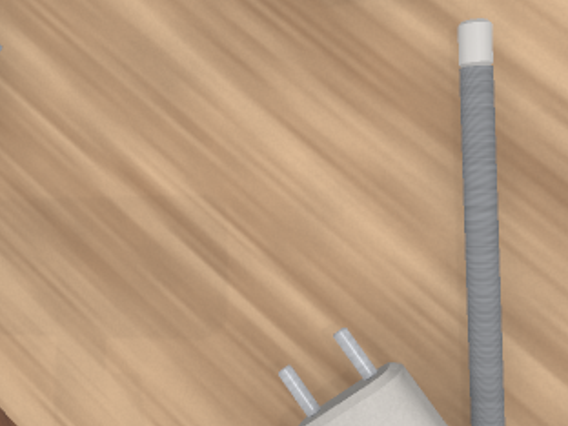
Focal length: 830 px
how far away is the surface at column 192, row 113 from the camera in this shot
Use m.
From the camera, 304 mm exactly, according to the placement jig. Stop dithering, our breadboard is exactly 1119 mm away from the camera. 0.304 m
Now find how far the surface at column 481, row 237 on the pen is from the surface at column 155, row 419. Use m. about 0.137 m
